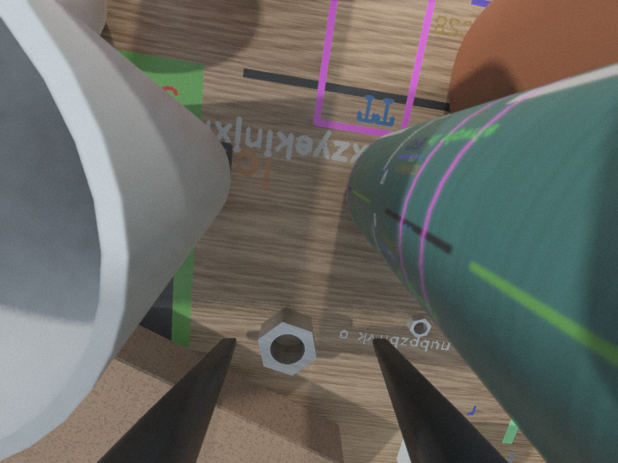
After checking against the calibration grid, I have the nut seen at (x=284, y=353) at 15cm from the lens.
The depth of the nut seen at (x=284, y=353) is 15cm.
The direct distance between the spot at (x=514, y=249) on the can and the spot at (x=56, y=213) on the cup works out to 13cm.
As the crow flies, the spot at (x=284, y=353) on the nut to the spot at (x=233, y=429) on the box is 4cm.
